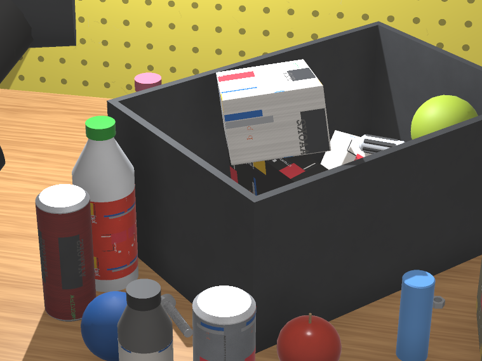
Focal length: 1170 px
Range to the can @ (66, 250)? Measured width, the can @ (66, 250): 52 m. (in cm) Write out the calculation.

52 m can't be right, so I'll go by the picture.
Actual span ≈ 5.2 cm
Endpoints: (40, 254), (92, 250)
Apparent span = √((92 - 40)² + (254 - 250)²) = 52 px
Distance from the camera = focal length × actual span / apparent span = 1170 × 5.2 / 52 = 117.0 cm
